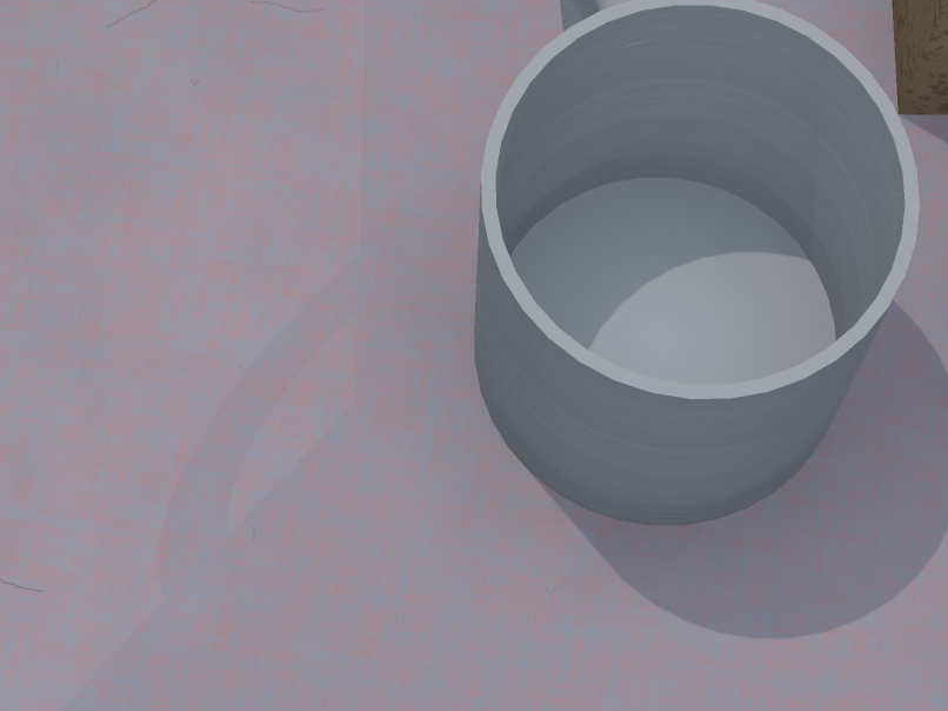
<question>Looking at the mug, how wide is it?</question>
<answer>Somewhere near 86 mm.</answer>
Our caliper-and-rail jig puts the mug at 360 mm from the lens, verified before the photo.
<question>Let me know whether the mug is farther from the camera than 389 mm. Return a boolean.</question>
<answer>False</answer>
